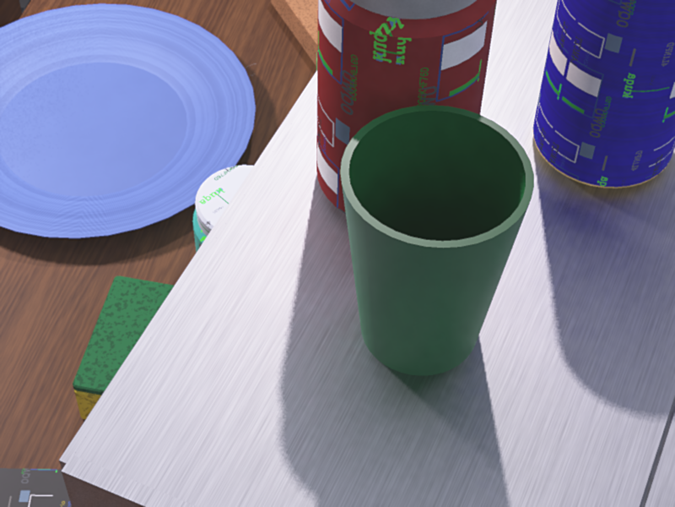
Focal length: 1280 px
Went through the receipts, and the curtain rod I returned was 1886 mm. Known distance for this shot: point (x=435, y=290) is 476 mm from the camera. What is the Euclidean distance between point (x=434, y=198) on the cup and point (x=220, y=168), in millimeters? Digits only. 490
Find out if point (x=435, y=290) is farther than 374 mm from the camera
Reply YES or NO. YES.
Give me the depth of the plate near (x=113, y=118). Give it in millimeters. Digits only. 1050
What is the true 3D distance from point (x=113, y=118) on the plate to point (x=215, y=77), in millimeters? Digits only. 92
